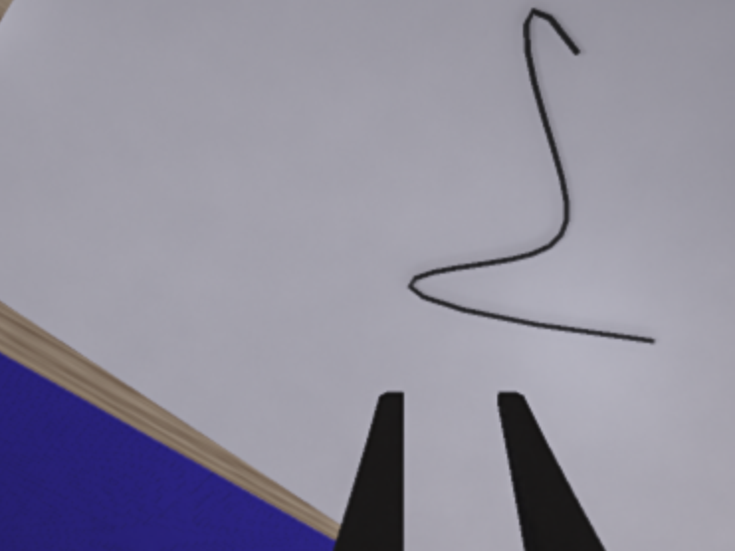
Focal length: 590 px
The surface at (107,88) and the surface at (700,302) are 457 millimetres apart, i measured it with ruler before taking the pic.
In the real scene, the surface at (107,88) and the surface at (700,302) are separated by 457 millimetres, point to point.
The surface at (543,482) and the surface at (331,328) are 358 millimetres apart.
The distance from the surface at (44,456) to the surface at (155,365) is 1455 millimetres.
